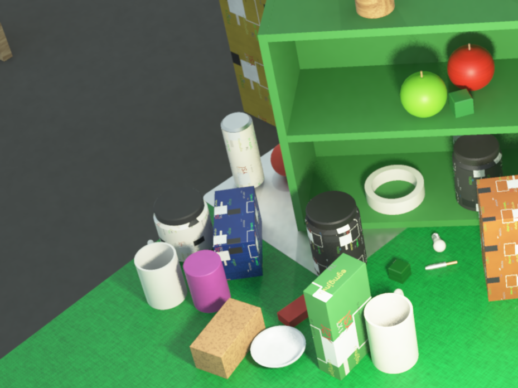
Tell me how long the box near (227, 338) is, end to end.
0.12 m
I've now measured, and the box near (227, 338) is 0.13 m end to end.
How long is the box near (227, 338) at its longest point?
0.13 m
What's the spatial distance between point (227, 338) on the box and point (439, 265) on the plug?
0.39 m
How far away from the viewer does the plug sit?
2.11 m
